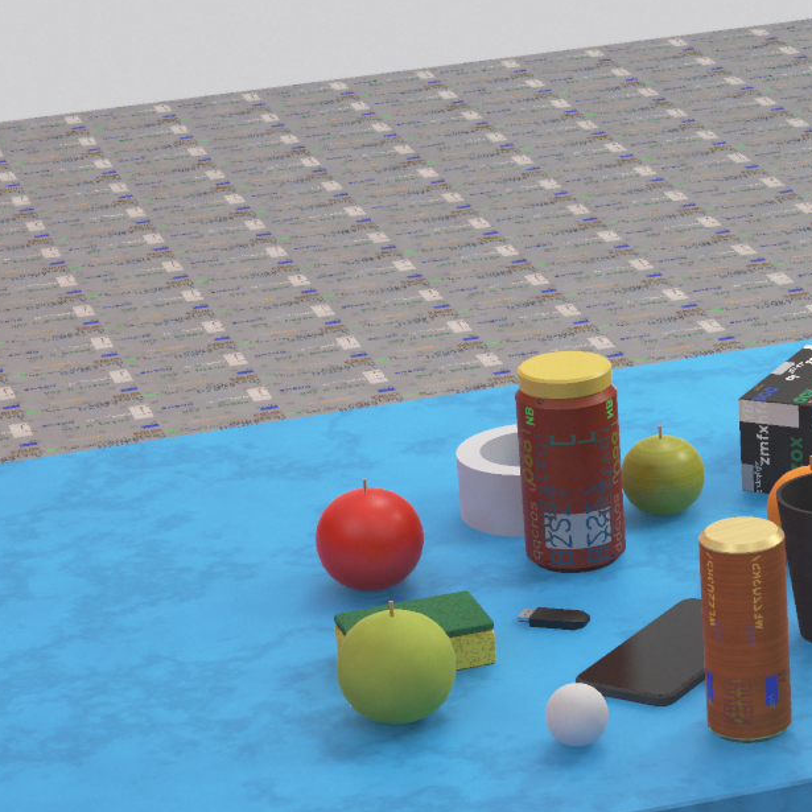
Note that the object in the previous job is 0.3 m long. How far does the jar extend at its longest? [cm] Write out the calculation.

Depth: about 239.7 cm
Opposite edges: (563, 351), (576, 572)
Span in the image = sqrt((576 - 563)^2 + (572 - 351)^2) = 221 px
Focal length: about 3430 px
Actual span = depth * span in the image / focal length = 239.7 * 221 / 3430 = 15.4 cm
